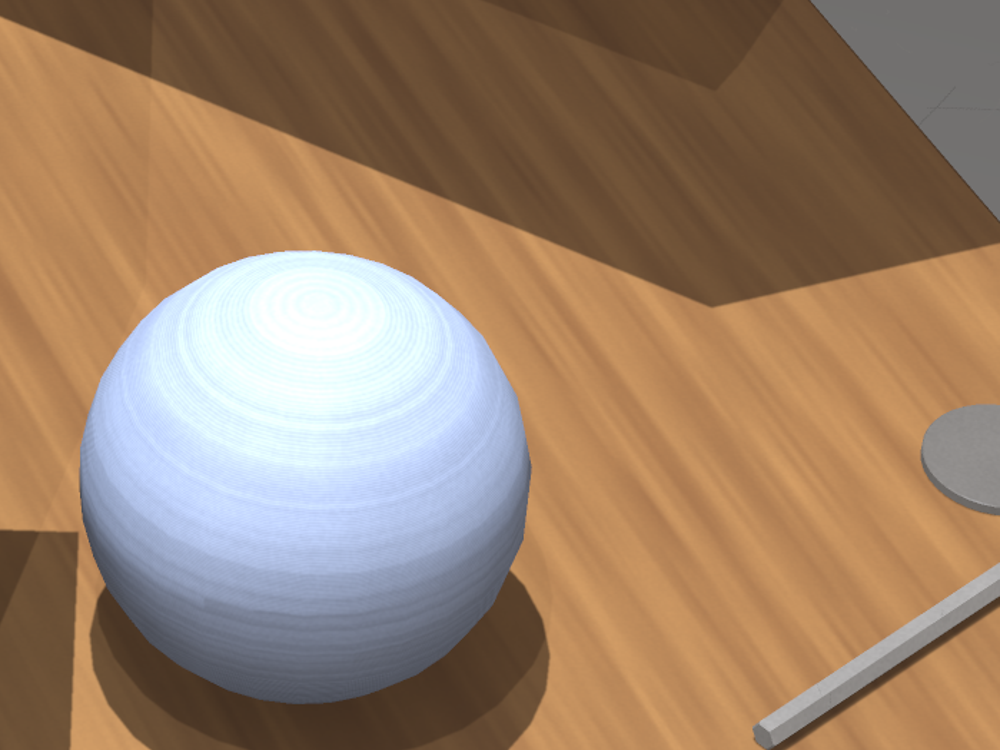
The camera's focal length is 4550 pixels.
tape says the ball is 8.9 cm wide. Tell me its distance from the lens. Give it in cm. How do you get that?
Actual span: about 8.9 cm (given)
Edges: (103, 375), (506, 577)
Span in pixels = sqrt((506 - 103)^2 + (577 - 375)^2) = 451 px
Depth = focal length * actual span / span in pixels = 4550 * 8.9 / 451 = 89.8 cm
